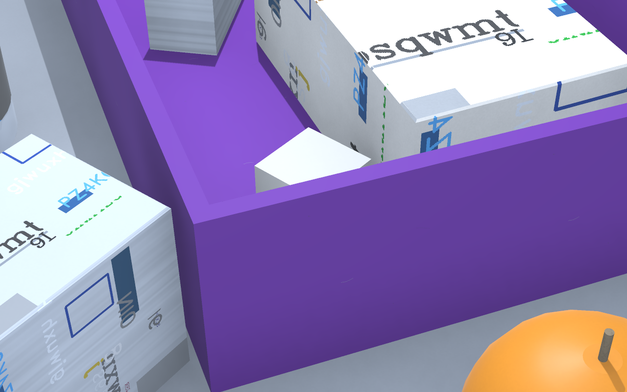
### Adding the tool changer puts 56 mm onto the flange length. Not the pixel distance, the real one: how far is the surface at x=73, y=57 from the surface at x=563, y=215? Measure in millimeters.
254 mm.

